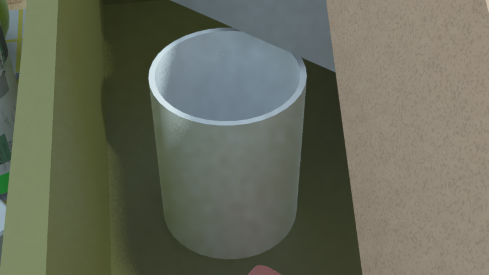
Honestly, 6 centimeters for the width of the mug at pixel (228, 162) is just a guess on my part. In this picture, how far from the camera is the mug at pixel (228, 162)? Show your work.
Real size ≈ 7.4 cm
Edges: (156, 143), (301, 143)
Apparent size = 301 - 156 = 145 px
Focal length ≈ 750 px
Distance from the camera = focal length × real size / apparent size = 750 × 7.4 / 145 = 38.3 cm
